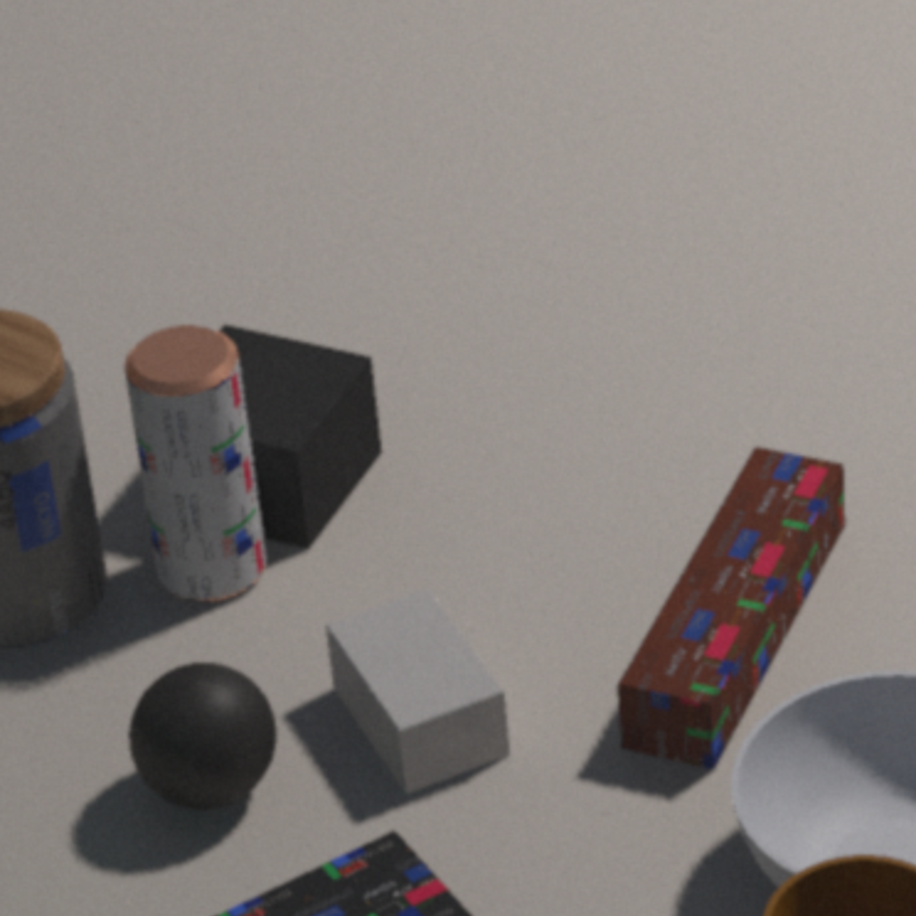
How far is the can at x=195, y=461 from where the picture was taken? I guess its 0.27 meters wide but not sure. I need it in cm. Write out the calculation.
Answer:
Actual size ≈ 5.1 cm
Opposite edges: (141, 471), (249, 455)
Size in the image = sqrt((249 - 141)^2 + (471 - 455)^2) = 109 px
Focal length ≈ 4030 px
Distance from the camera = focal length * actual size / size in the image = 4030 * 5.1 / 109 = 188.6 cm
